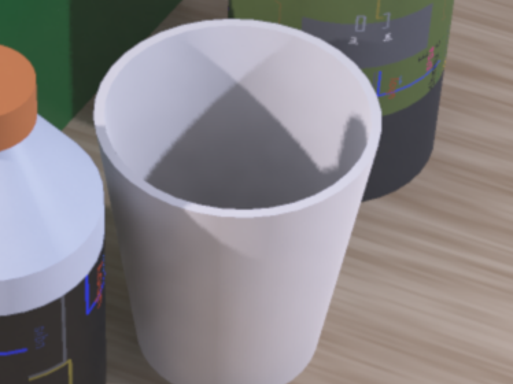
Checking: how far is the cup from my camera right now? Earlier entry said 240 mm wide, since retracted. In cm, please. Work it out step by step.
True size ≈ 7.8 cm
Edges: (103, 168), (347, 242)
Size in pixels = √((347 − 103)² + (242 − 168)²) = 255 px
Focal length ≈ 2220 px
Distance = focal length × true size / size in pixels = 2220 × 7.8 / 255 = 67.9 cm
